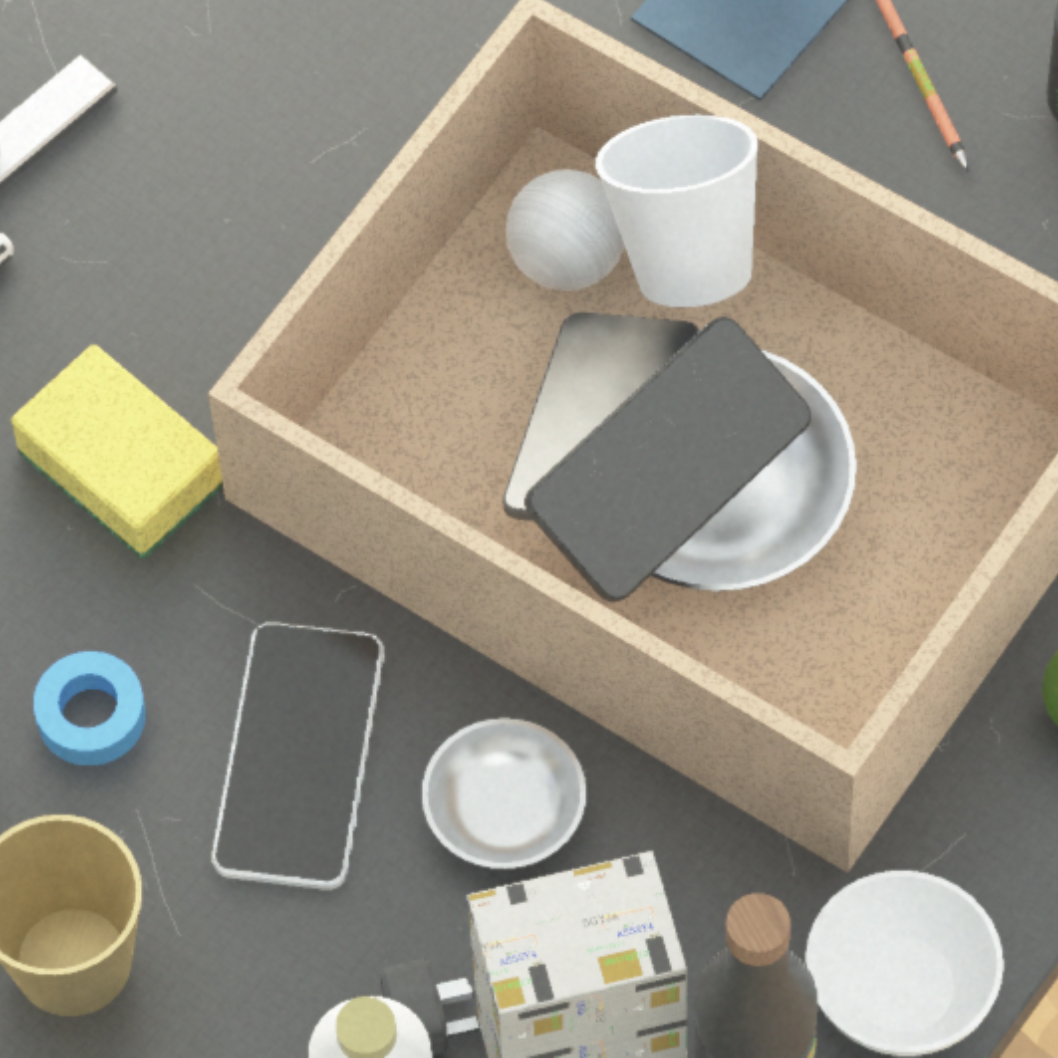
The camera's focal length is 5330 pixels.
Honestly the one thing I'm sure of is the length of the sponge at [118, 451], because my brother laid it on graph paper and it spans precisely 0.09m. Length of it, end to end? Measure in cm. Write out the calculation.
Physical size ≈ 9.0 cm (given)
Answer: 9.0 cm
